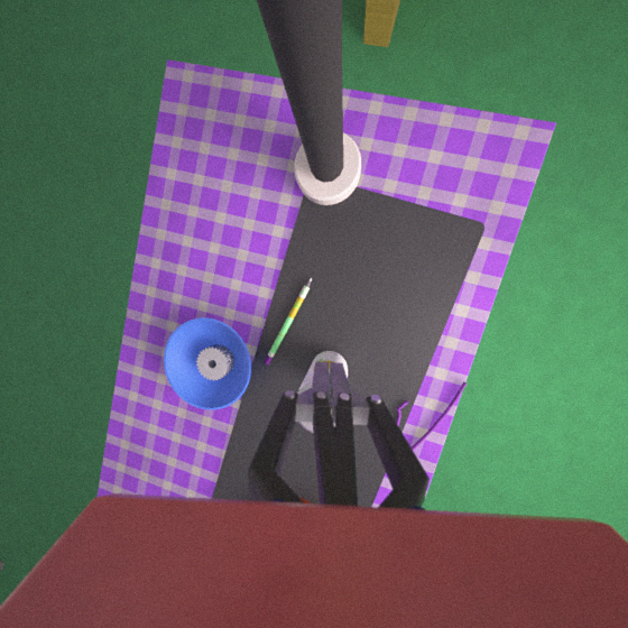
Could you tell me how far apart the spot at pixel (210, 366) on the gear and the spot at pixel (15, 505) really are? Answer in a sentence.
A string stretched from the spot at pixel (210, 366) on the gear to the spot at pixel (15, 505) would measure 214.5 centimeters.
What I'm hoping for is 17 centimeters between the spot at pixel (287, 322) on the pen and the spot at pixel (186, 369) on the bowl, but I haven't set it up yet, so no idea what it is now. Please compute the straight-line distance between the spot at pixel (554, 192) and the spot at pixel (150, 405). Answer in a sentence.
Measured in 3D, the distance from the spot at pixel (554, 192) to the spot at pixel (150, 405) is 140 centimeters.
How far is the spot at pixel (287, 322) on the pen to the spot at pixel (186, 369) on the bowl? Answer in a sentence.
Going straight from the spot at pixel (287, 322) on the pen to the spot at pixel (186, 369) on the bowl covers 18.2 centimeters.
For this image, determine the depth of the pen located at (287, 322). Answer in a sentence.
The depth of the pen located at (287, 322) is 35.7 centimeters.
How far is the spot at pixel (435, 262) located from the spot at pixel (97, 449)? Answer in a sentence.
As the crow flies, the spot at pixel (435, 262) to the spot at pixel (97, 449) is 180.7 centimeters.
